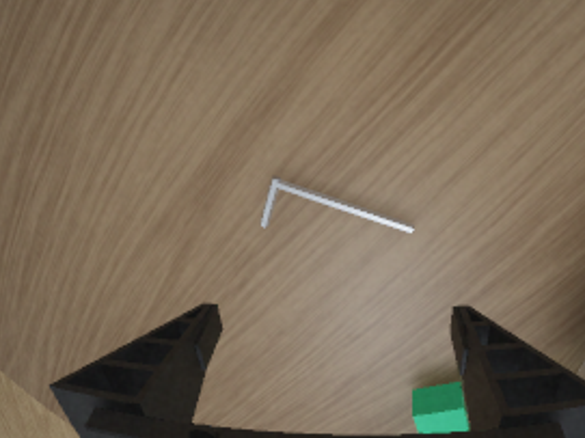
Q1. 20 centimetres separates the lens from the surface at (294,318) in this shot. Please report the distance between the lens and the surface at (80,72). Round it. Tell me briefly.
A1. That's 17 centimetres.

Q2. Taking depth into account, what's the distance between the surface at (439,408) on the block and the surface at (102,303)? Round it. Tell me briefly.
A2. It comes to 18 centimetres.

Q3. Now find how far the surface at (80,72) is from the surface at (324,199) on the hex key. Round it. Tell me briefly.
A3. I get 11 centimetres.

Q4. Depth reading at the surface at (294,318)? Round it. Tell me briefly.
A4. 20 centimetres from the camera.

